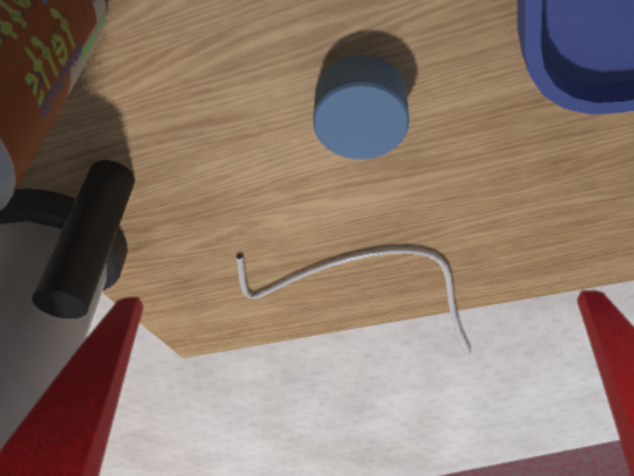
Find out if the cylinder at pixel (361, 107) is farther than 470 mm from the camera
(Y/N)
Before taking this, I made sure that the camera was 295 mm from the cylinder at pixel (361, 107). N.
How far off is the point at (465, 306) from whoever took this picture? The camera is 489 mm from the point at (465, 306).
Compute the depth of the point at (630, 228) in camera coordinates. The camera is 400 mm from the point at (630, 228).
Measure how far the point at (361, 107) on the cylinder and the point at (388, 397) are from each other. It comes to 440 mm.
